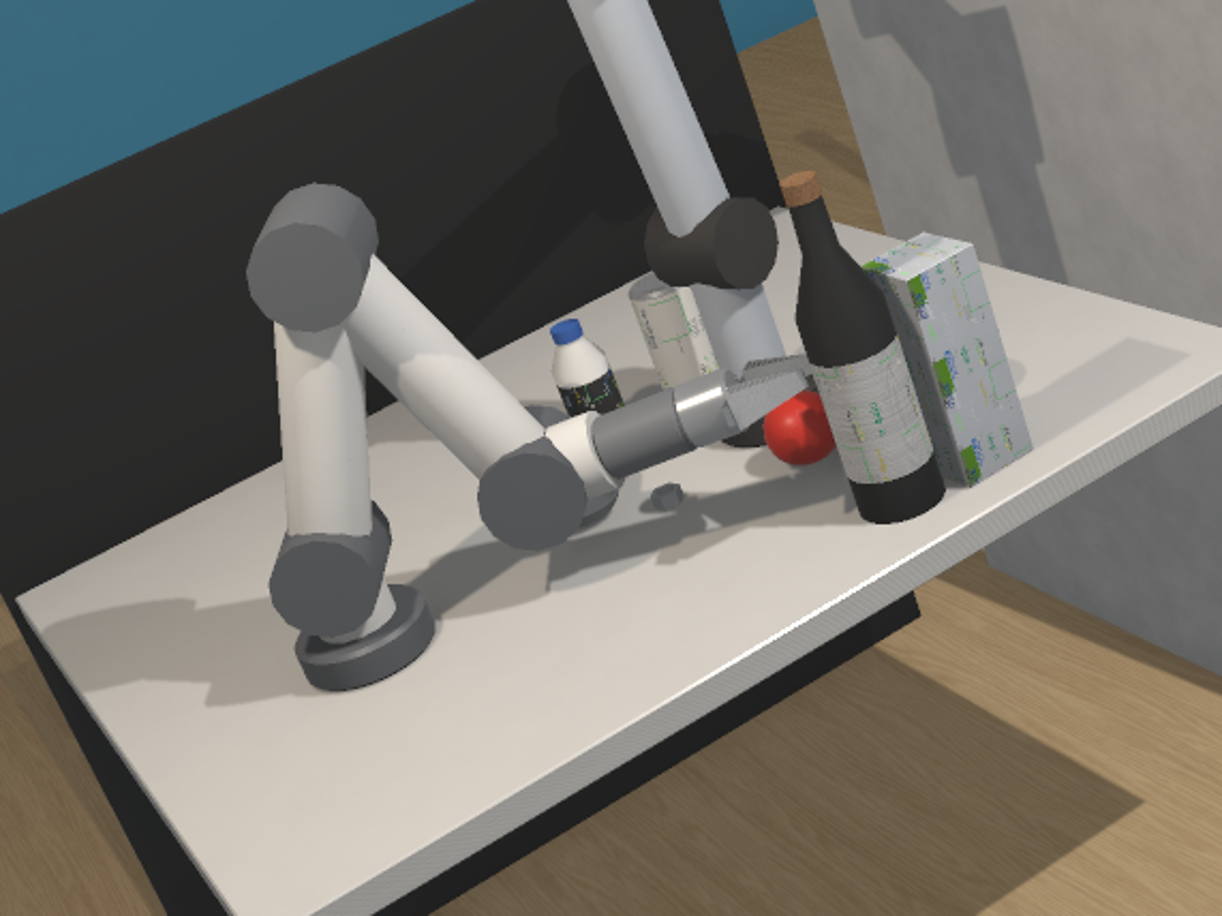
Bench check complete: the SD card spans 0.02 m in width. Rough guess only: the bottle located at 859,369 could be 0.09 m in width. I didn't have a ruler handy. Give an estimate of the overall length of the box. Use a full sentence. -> Along its longest axis, the box measures 0.21 m.
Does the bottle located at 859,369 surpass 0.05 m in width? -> yes
